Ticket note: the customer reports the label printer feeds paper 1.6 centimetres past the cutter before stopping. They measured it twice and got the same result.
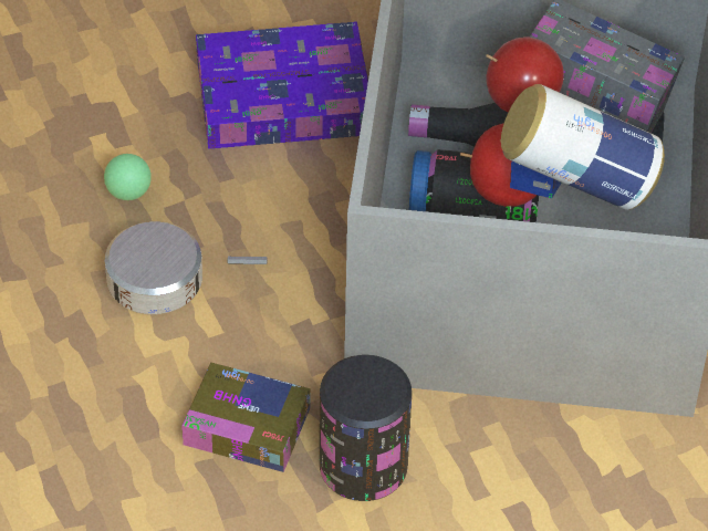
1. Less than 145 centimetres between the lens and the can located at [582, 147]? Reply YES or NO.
NO
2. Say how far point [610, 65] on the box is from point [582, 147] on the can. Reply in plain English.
The vector from point [610, 65] on the box to point [582, 147] on the can has a length of 20 centimetres.
